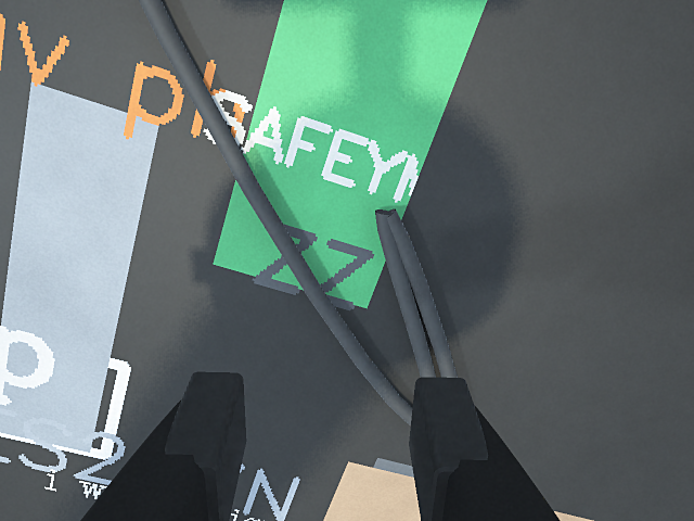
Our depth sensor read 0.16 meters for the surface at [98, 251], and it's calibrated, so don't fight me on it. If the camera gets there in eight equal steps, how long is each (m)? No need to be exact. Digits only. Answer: 0.02
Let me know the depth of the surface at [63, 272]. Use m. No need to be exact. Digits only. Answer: 0.16
